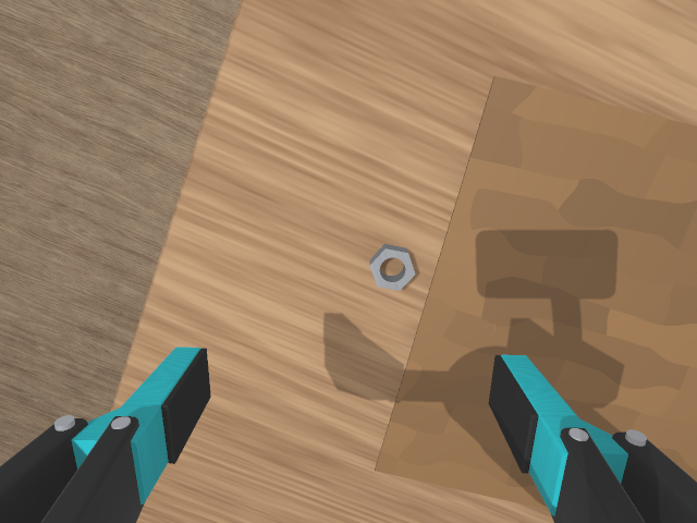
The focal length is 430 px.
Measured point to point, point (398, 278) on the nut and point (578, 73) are 161 mm apart.
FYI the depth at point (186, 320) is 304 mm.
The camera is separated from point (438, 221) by 278 mm.
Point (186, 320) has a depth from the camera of 304 mm.
